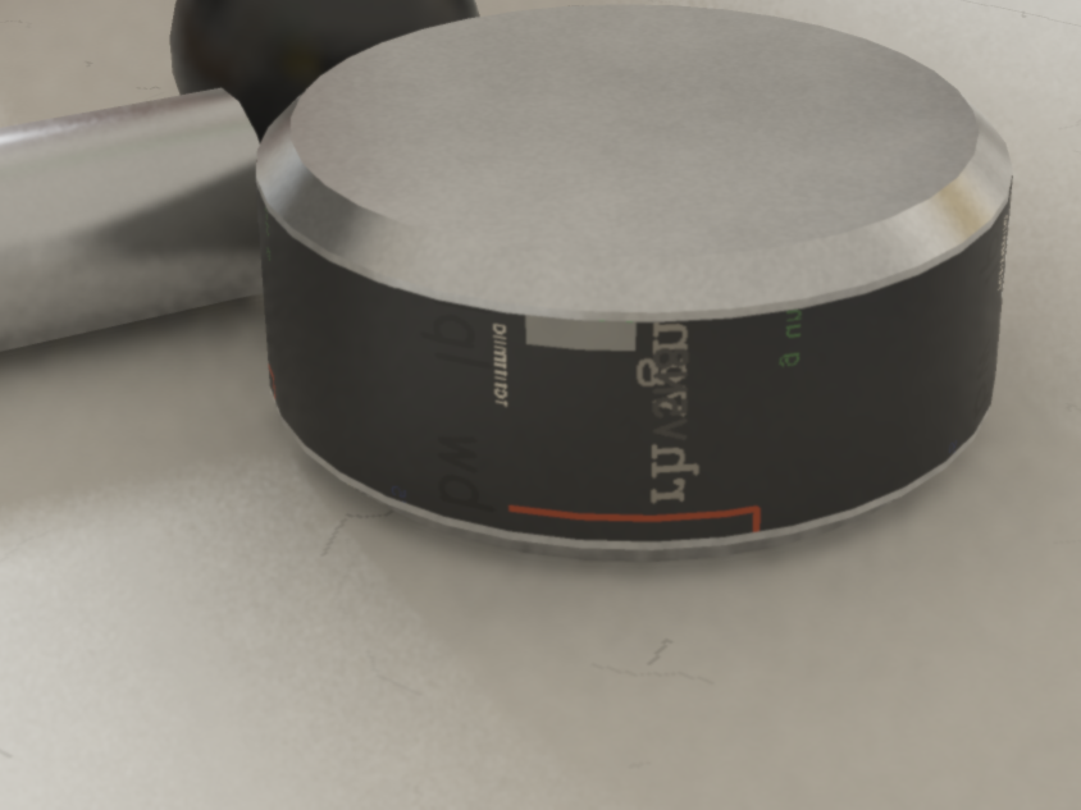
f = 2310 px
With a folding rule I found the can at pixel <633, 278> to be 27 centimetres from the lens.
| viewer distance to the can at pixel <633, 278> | 27 centimetres |
